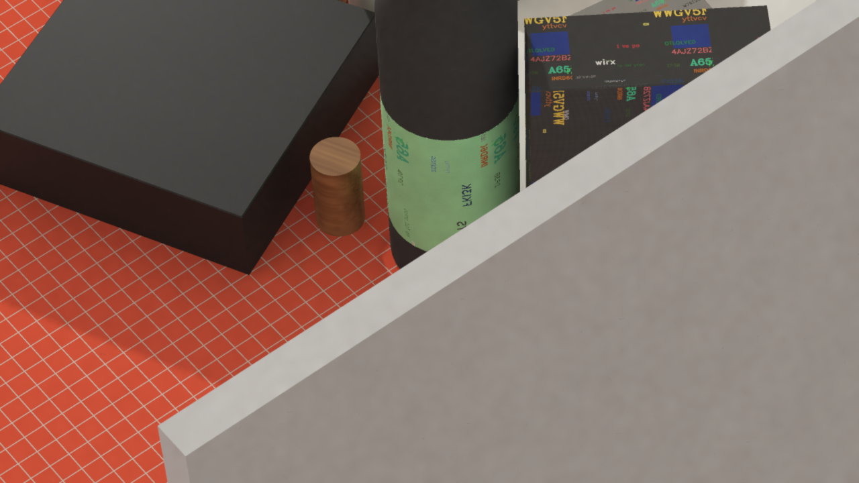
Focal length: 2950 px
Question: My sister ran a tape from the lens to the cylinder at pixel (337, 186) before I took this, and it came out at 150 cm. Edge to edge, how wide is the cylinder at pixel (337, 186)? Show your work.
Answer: Depth ≈ 150.0 cm (your figure)
Endpoints: (312, 189), (362, 184)
Size in pixels = √((362 - 312)² + (189 - 184)²) = 50 px
Actual size = depth · size in pixels / focal length = 150.0 · 50 / 2950 = 2.5 cm
